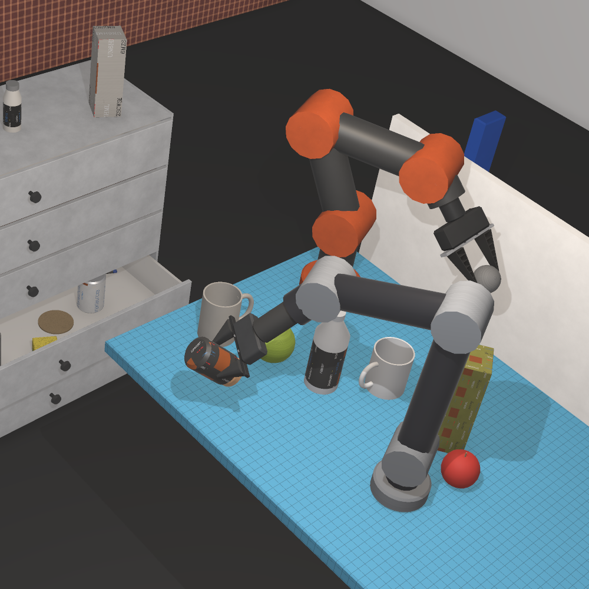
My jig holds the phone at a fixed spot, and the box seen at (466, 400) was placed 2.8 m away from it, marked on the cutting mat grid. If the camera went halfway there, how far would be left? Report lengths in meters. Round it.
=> 1.4 m
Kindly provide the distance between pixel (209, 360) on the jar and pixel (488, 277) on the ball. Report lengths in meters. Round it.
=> 0.8 m
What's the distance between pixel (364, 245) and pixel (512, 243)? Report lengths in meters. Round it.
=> 0.6 m
